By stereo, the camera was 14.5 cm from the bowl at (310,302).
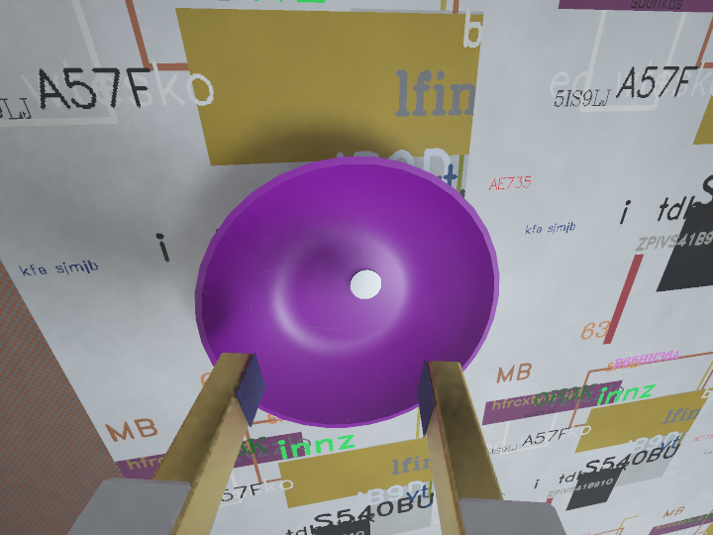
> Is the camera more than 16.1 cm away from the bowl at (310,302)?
No.
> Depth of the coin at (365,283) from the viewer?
About 14.4 cm.
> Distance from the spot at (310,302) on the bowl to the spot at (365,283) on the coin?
About 3.2 cm.
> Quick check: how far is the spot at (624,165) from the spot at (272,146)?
About 18.6 cm.
